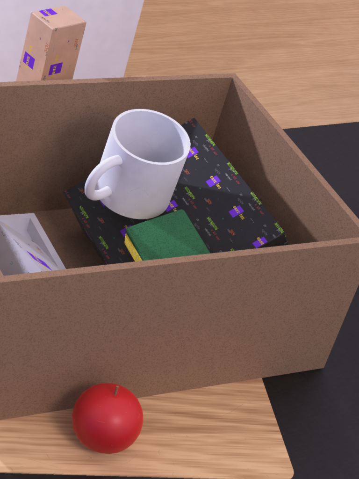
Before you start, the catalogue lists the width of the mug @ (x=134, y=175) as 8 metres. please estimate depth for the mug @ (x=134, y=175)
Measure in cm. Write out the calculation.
8 metres can't be right, so I'll go by the picture.
True size: about 8.0 cm
Opposite edges: (105, 147), (177, 180)
Size in pixels = sqrt((177 - 105)^2 + (180 - 147)^2) = 79 px
Focal length: about 1460 px
Distance from the camera = focal length * true size / size in pixels = 1460 * 8.0 / 79 = 147.8 cm
